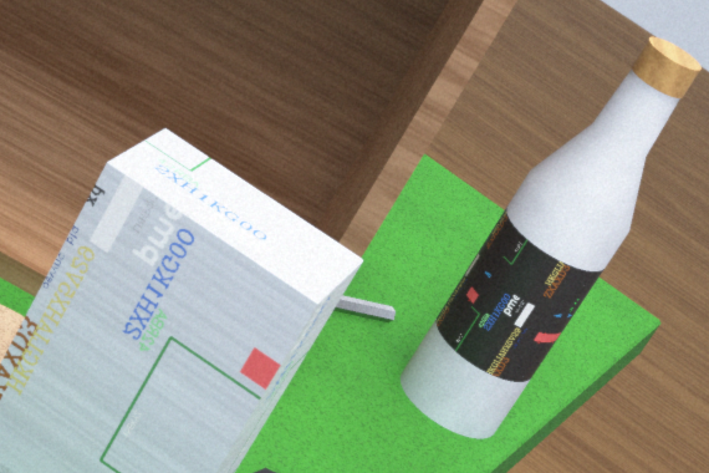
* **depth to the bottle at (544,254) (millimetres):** 1089
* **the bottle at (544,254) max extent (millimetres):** 236
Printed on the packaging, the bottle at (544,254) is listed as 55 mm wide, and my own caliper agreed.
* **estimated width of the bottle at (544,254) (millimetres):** 55
